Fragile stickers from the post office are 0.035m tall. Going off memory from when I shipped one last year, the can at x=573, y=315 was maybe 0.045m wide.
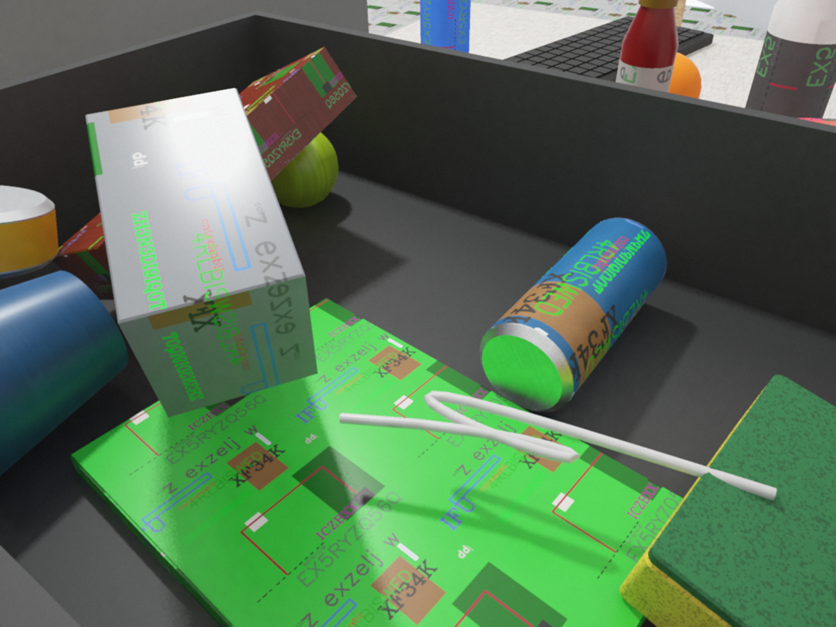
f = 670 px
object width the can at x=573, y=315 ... 0.05m
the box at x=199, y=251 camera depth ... 0.247m
